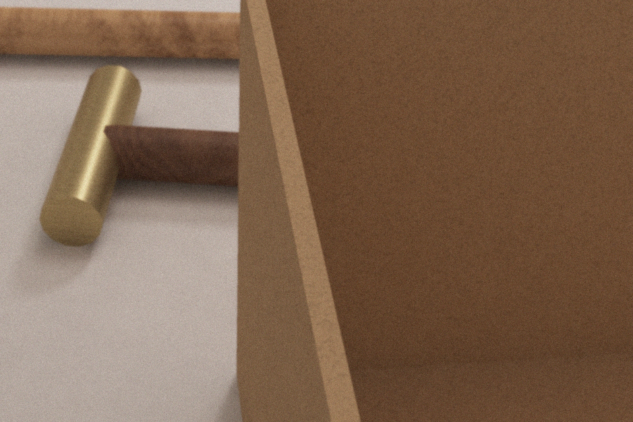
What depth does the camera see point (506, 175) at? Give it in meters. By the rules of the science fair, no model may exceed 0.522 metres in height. 0.452 metres
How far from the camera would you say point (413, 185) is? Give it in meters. 0.449 metres
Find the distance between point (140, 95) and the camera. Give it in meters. 0.633 metres
